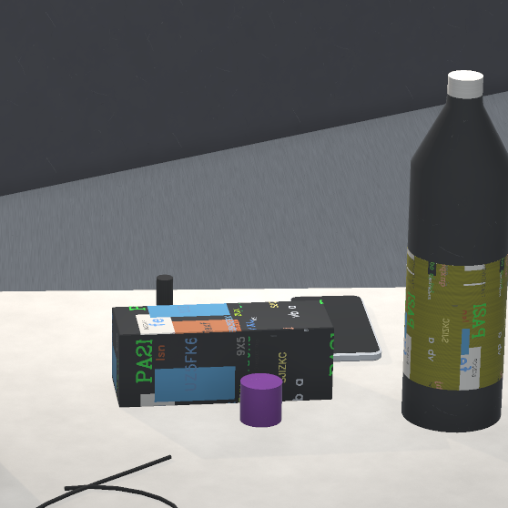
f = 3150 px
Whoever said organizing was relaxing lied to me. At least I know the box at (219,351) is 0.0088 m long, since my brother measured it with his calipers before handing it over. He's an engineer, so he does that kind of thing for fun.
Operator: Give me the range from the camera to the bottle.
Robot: Roughly 2.68 m.
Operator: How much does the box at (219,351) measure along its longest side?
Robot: That 0.0088 m doesn't fit this picture. I'd estimate 0.19 m.
